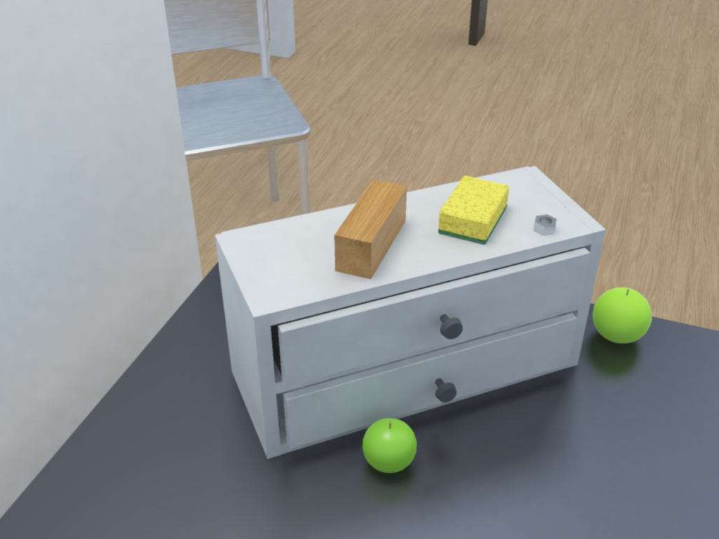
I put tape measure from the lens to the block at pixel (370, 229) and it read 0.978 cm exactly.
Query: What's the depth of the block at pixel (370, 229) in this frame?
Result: About 0.978 meters, going by the photo. Is 0.978 cm a typo?
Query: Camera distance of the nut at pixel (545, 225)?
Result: 1.052 meters from the camera.
